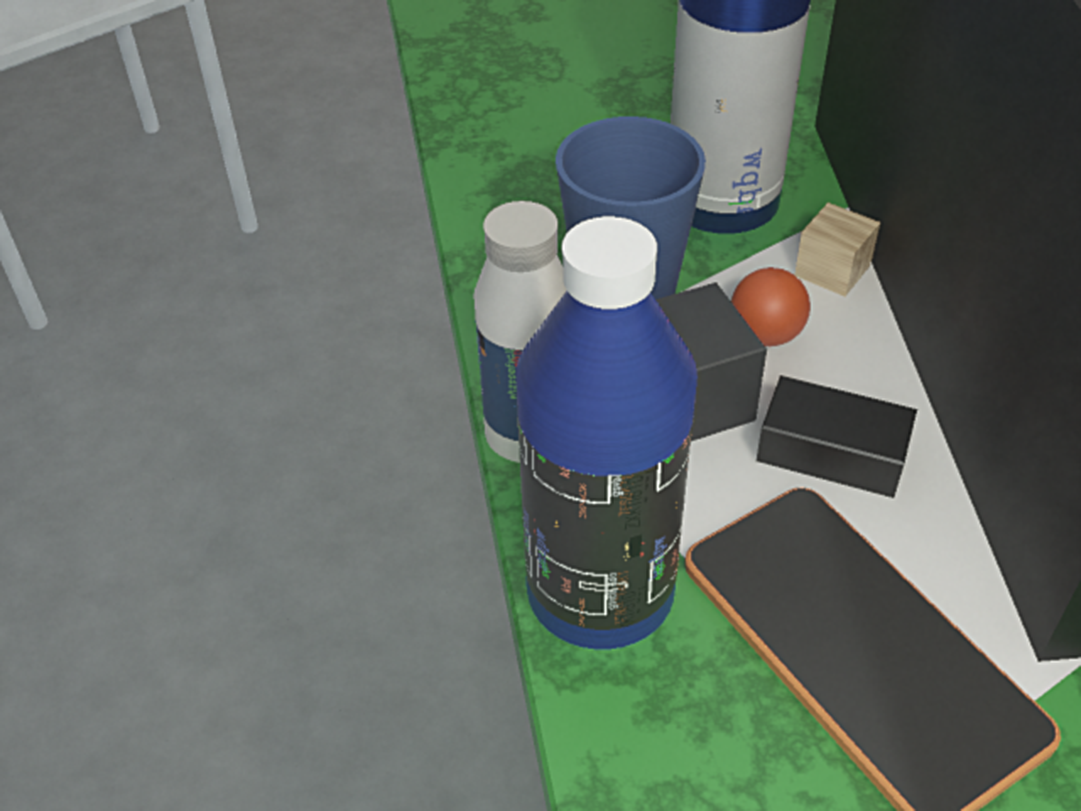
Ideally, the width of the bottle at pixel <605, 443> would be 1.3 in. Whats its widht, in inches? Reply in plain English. The bottle at pixel <605, 443>: about 2.4 in.
